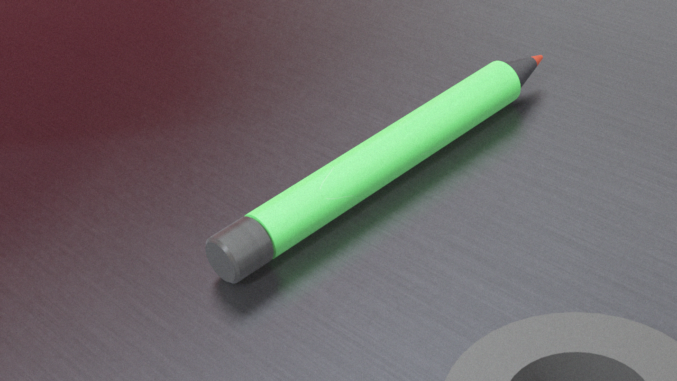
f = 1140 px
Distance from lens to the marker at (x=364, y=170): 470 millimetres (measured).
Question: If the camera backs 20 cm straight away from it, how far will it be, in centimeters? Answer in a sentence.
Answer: That comes to 67 cm.

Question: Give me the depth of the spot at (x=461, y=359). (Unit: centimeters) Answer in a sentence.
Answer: Relative to the camera, the spot at (x=461, y=359) sits at a depth of 35.7 cm.

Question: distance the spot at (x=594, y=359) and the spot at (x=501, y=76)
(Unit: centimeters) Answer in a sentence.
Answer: The segment joining the spot at (x=594, y=359) and the spot at (x=501, y=76) has a length of 19.5 cm.

